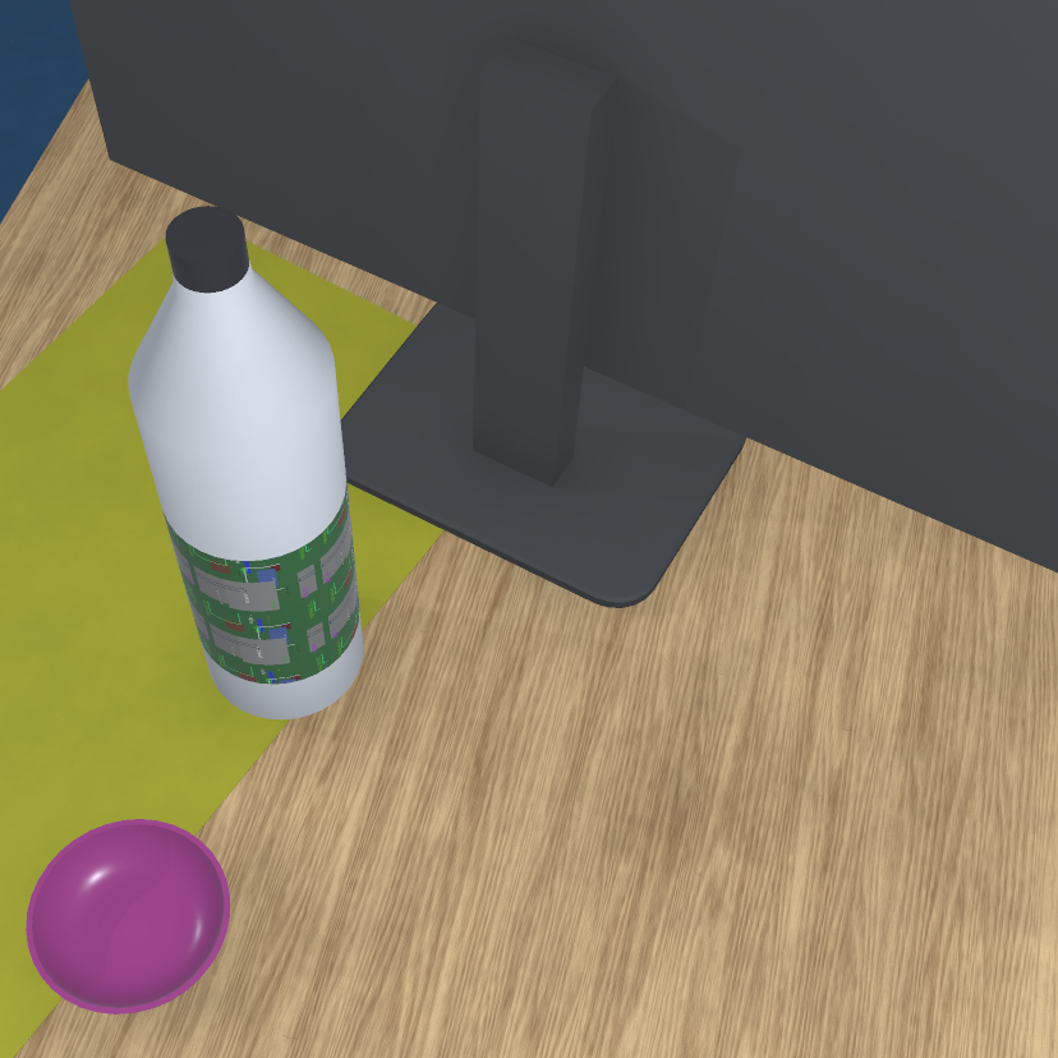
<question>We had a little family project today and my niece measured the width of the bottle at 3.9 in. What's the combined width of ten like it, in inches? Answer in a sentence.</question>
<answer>Going by the figure you gave, it's 39 in.</answer>
